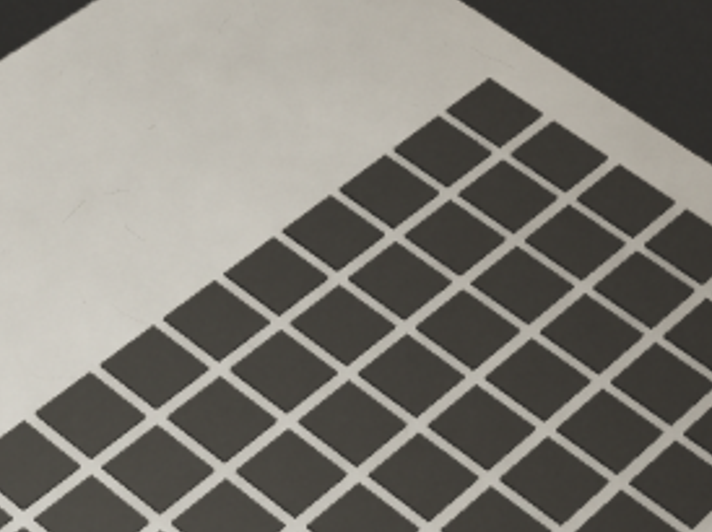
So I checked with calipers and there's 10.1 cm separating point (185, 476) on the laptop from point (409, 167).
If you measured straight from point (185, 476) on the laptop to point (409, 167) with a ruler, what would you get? 10.1 cm.
